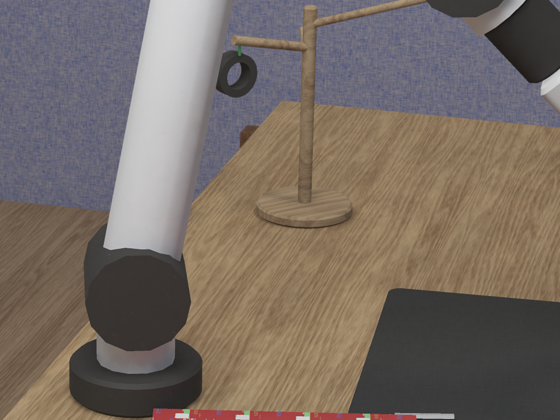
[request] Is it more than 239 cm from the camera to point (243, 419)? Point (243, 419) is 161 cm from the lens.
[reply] No
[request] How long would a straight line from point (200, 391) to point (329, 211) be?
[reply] 42 cm
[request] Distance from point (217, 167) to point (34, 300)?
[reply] 55 cm
